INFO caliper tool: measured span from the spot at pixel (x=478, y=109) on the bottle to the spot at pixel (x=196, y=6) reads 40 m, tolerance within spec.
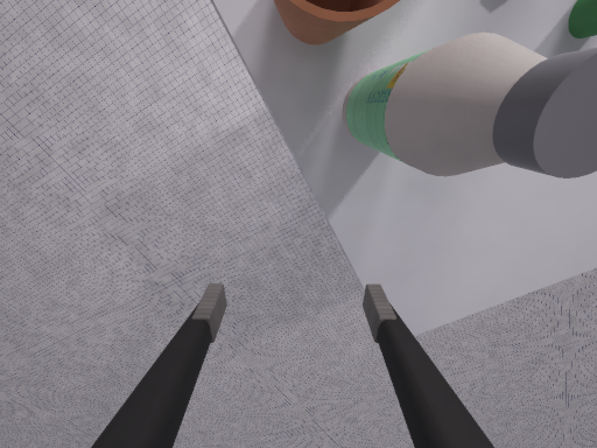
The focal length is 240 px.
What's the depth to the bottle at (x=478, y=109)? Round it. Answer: 3 inches.
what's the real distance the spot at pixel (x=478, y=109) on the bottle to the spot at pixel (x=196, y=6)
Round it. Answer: About 40 inches, going by the photo. Is 40 m a typo?
